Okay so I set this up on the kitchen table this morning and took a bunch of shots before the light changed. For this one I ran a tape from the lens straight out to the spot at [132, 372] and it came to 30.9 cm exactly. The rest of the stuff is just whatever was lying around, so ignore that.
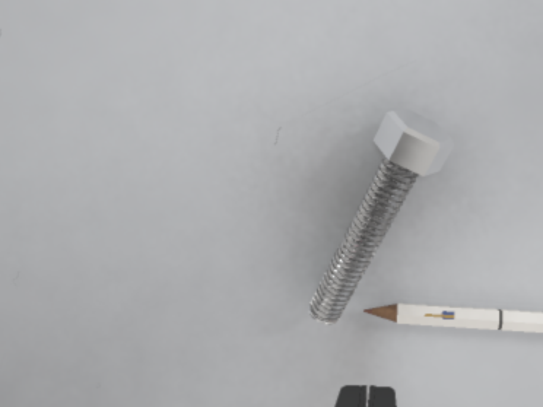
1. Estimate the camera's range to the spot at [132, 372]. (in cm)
30.9
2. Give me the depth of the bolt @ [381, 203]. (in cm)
20.7
